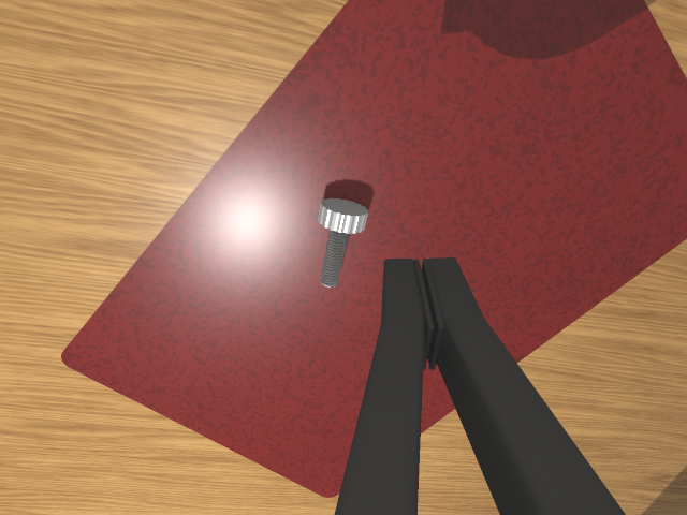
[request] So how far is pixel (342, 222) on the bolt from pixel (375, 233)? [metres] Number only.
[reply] 0.042
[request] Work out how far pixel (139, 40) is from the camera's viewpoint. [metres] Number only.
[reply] 0.198
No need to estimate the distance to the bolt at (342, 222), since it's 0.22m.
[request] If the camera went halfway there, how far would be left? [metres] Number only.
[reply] 0.11
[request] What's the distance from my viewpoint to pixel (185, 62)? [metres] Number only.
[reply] 0.205
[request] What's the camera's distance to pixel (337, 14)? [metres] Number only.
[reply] 0.2
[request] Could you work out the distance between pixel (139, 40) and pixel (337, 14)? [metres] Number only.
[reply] 0.102
